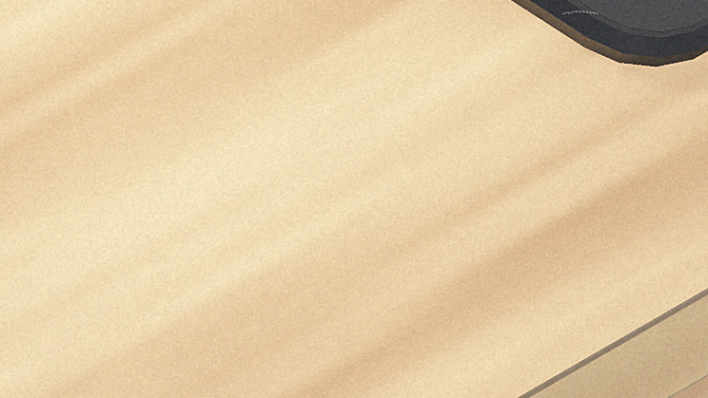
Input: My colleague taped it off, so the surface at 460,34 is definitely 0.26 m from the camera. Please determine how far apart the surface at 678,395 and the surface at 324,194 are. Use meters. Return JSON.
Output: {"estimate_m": 0.418}
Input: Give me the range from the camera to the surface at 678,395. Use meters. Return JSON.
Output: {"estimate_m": 0.671}
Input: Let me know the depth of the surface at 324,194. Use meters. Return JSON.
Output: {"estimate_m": 0.259}
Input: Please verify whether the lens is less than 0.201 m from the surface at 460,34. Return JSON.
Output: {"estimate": false}
